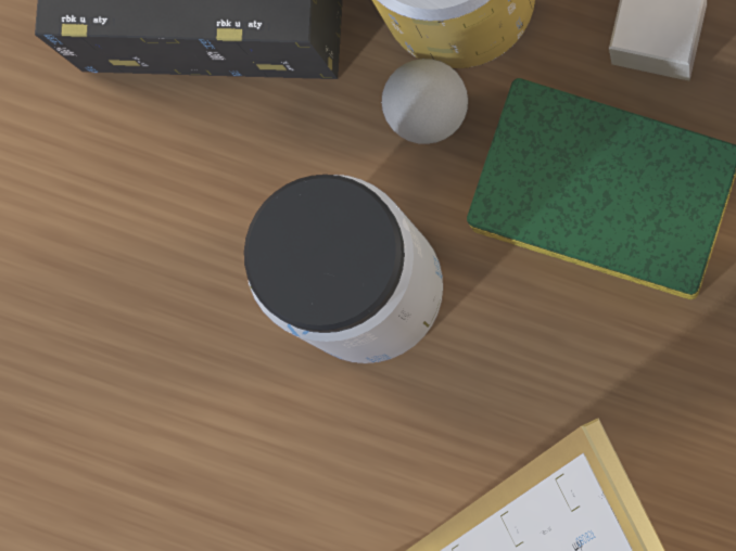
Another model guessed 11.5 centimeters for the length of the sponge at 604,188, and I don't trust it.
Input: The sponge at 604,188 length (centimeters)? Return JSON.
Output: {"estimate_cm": 11.2}
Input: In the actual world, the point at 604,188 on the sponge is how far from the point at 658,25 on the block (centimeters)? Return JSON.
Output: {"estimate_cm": 7.9}
